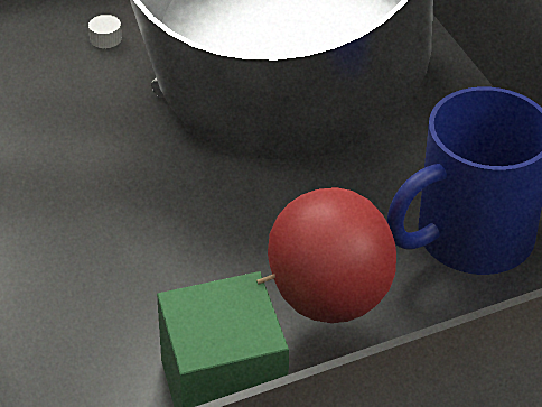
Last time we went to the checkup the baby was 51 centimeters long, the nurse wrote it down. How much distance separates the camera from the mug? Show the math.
Real size ≈ 7.5 cm
Opposite edges: (425, 156), (541, 203)
Apparent size = √((541 − 425)² + (203 − 156)²) = 125 px
Focal length ≈ 1360 px
Depth = focal length × real size / apparent size = 1360 × 7.5 / 125 = 81.6 cm
